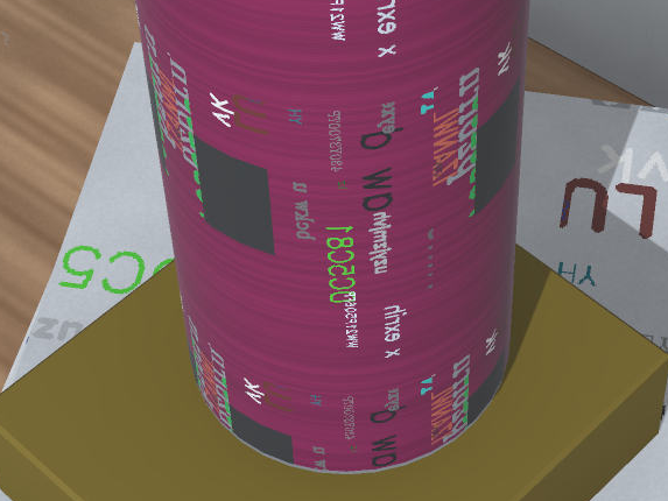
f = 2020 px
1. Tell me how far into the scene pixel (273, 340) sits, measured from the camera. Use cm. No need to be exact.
30 cm
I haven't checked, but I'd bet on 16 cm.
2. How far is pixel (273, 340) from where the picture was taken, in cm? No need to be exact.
30 cm
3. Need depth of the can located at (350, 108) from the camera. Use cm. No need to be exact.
25 cm
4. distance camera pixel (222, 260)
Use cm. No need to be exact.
29 cm
